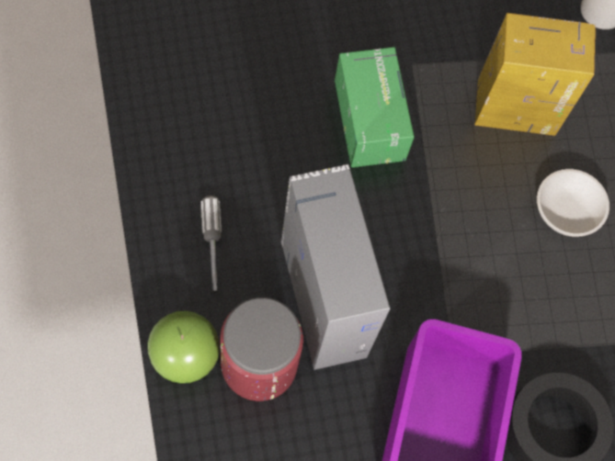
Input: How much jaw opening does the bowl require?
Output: 0.08 m.
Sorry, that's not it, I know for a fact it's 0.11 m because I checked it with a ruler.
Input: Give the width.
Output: 0.11 m.
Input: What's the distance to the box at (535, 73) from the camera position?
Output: 1.71 m.
